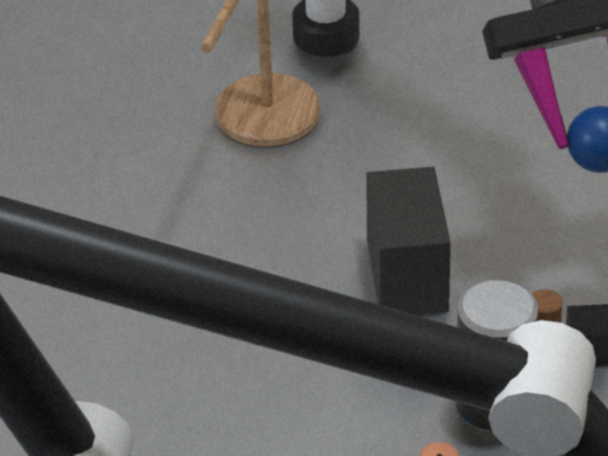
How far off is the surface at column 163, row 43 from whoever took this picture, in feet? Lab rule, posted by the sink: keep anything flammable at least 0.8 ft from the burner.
7.7 ft
